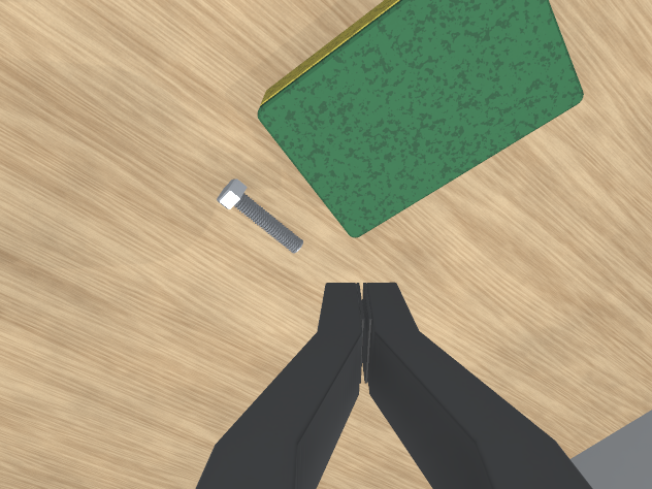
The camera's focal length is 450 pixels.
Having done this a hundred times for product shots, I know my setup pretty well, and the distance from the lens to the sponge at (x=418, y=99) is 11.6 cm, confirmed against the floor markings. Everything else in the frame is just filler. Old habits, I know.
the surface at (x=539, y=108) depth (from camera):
11.8 cm
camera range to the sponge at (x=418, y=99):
11.6 cm
